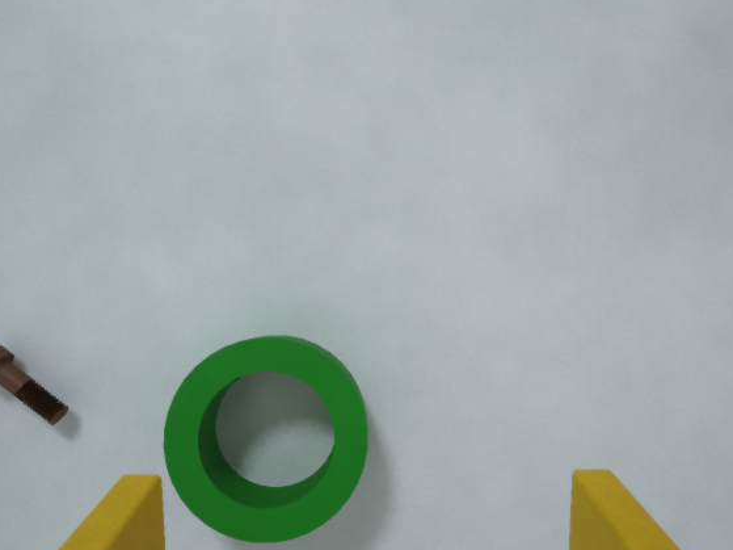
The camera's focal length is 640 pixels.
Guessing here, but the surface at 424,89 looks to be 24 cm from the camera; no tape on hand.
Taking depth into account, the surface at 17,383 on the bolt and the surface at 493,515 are 12.7 cm apart.
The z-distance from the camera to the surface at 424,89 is 17.6 cm.
